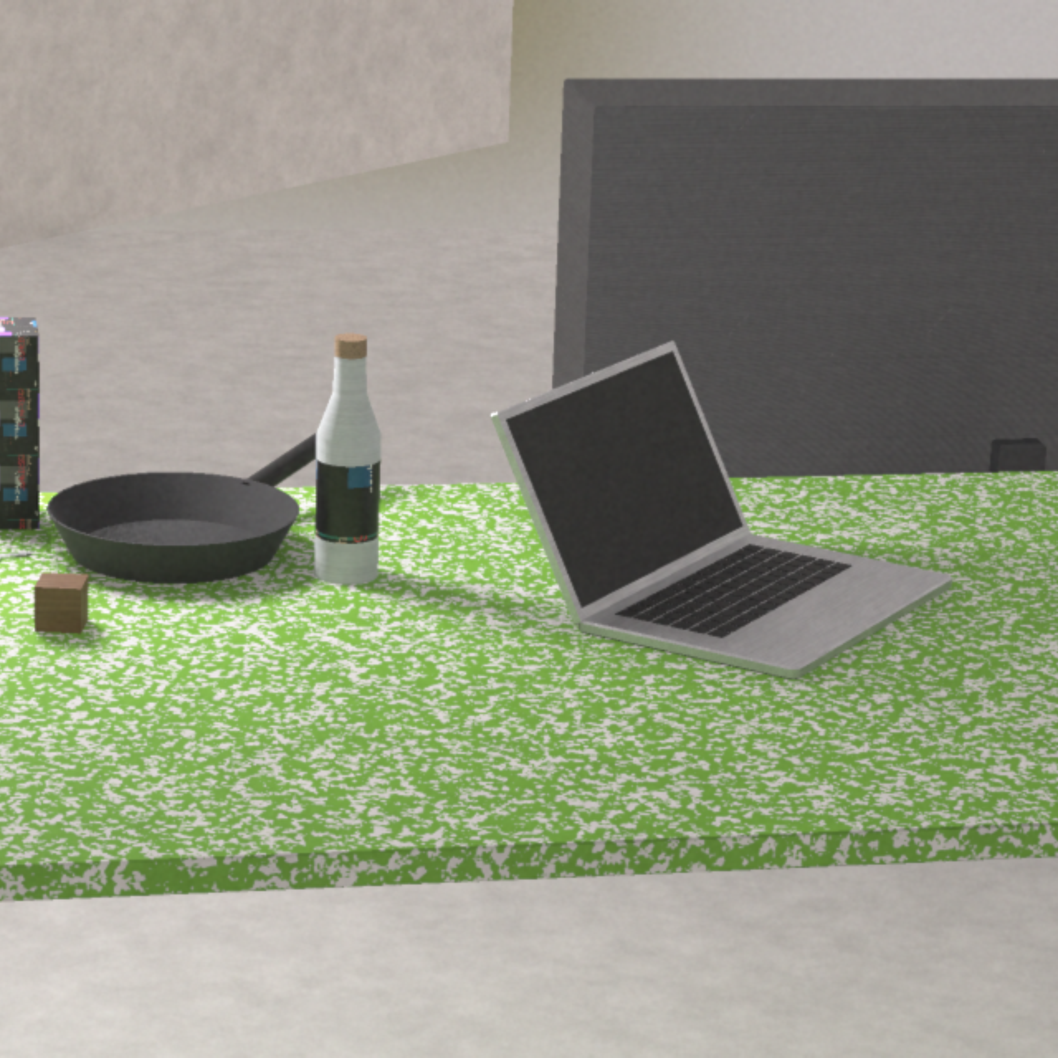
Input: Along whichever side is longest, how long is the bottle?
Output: 0.24 m
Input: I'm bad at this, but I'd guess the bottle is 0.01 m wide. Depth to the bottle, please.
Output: 3.5 m
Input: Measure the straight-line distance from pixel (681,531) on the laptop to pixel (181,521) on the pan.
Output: 0.5 m
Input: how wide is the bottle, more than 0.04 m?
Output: yes
